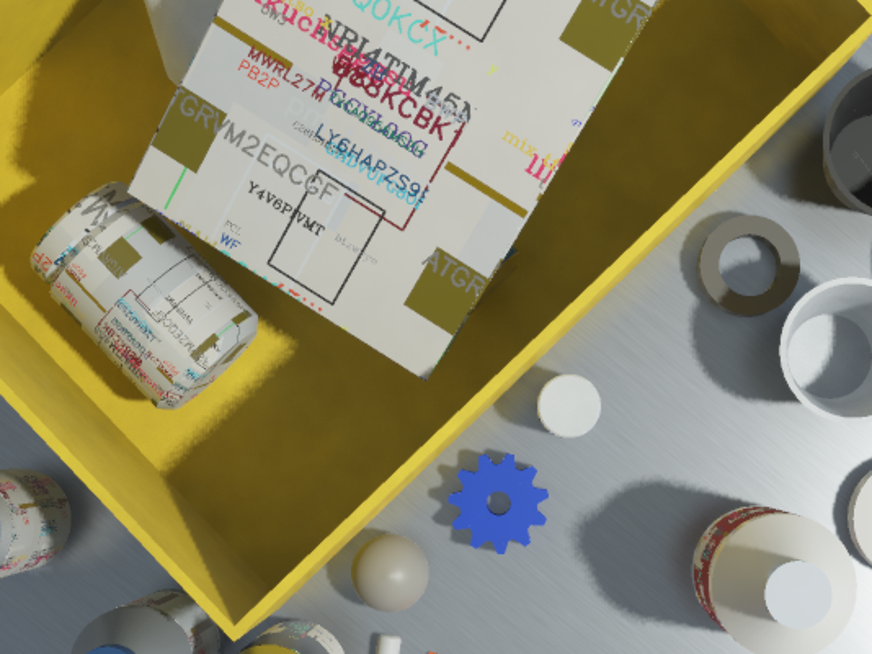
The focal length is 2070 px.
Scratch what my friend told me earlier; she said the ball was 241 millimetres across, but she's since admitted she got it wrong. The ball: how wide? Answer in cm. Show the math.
Distance ≈ 104.8 cm
Endpoints: (351, 573), (428, 573)
Span in the image = 428 - 351 = 77 px
True span = distance * span in the image / focal length = 104.8 * 77 / 2070 = 3.9 cm
